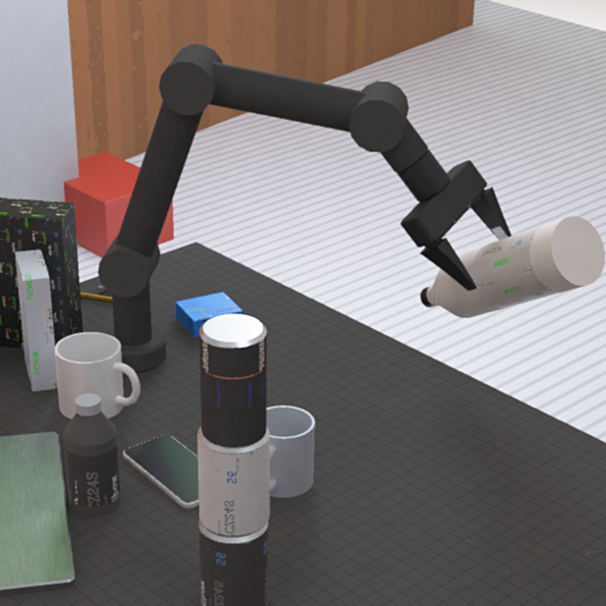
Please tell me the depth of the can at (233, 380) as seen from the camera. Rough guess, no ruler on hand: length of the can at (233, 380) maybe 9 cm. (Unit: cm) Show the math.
Real size: about 13.3 cm
Endpoints: (233, 314), (233, 448)
Size in pixels = 448 - 314 = 134 px
Focal length: about 1420 px
Depth = focal length * real size / size in pixels = 1420 * 13.3 / 134 = 140.9 cm
